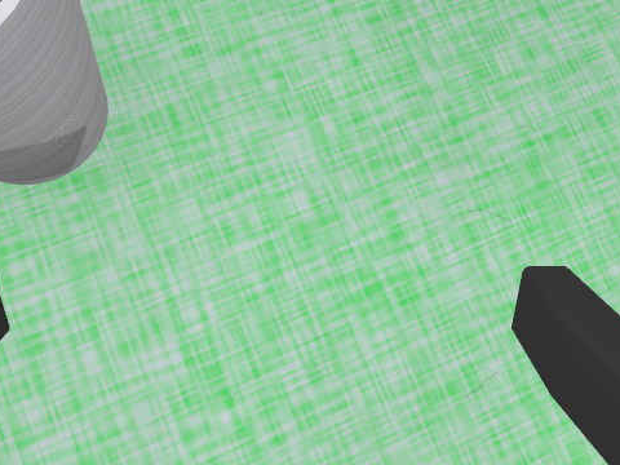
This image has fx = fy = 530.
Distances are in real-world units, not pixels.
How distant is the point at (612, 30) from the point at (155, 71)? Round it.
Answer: It comes to 20cm.
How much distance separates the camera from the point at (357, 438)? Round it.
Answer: I'd say 20cm.
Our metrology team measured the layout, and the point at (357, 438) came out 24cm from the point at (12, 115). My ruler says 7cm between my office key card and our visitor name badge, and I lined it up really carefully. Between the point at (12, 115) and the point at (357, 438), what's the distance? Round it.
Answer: It comes to 24cm.
